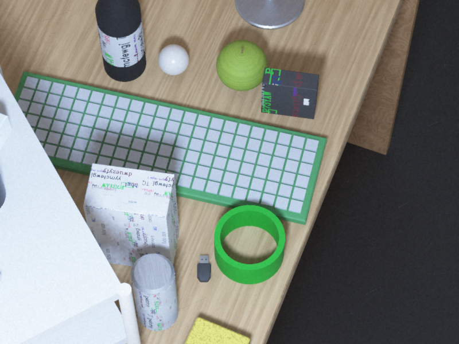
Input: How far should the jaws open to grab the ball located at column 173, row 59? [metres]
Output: 0.04
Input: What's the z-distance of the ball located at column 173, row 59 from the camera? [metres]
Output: 1.95
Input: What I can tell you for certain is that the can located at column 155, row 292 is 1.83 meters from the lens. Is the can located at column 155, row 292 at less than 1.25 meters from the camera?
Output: No
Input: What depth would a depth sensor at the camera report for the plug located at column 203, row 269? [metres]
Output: 1.99
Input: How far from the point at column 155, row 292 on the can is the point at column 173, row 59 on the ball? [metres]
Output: 0.42
